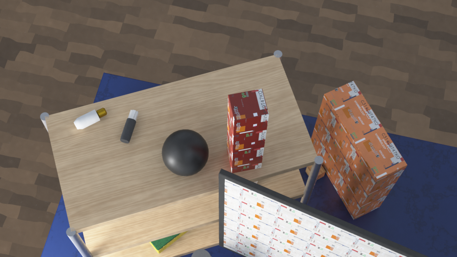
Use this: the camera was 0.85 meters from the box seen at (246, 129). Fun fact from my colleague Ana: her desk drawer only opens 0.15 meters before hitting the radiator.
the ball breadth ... 0.06 meters.
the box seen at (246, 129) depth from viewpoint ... 0.85 meters.
